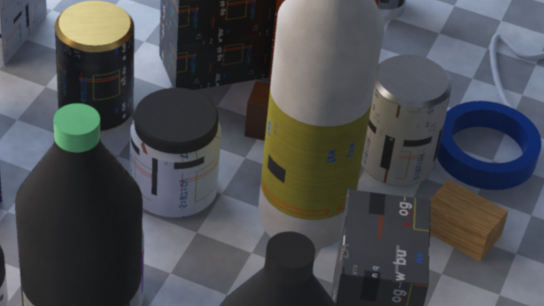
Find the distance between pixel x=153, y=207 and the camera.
Around 1264 millimeters.
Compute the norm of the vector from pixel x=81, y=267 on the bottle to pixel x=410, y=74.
Looks like 446 millimeters.
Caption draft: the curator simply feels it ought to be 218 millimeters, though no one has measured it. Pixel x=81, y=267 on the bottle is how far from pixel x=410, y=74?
Estimated: 446 millimeters.
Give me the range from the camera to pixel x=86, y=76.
Approximately 1294 millimeters.
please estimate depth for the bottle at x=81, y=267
That's 947 millimeters.
